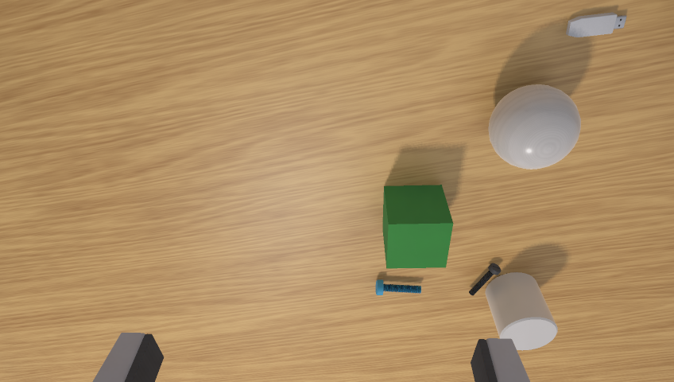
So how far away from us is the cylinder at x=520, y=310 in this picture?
~378 mm
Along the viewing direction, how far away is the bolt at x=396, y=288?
~417 mm
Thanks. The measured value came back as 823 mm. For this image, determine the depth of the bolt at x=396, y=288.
823 mm
